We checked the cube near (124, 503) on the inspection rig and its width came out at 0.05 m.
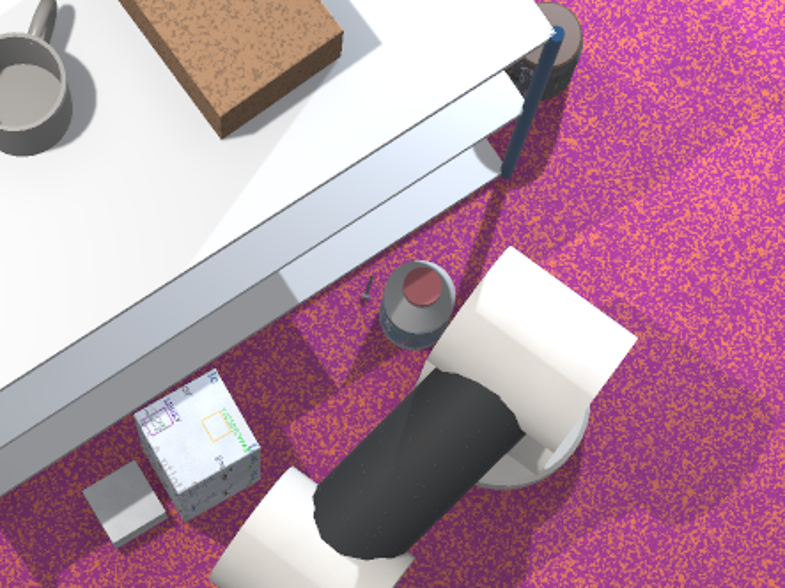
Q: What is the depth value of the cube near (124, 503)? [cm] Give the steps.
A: True size = 5.0 cm (from the question)
Endpoints: (100, 519), (150, 489)
Apparent size = sqrt((150 - 100)^2 + (519 - 489)^2) = 58 px
Focal length ≈ 3090 px
Depth = focal length * true size / apparent size = 3090 * 5.0 / 58 = 266.4 cm
